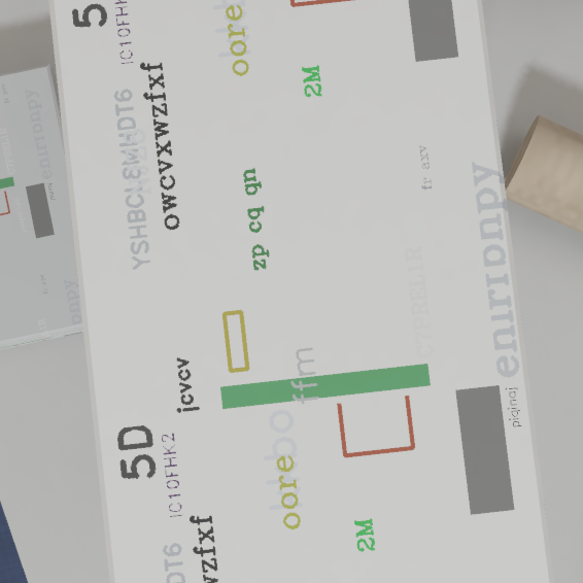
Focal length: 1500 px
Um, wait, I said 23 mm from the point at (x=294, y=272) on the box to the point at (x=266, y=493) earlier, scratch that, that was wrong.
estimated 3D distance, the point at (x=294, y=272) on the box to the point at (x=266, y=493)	30 mm
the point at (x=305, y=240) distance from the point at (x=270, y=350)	16 mm
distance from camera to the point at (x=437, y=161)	208 mm
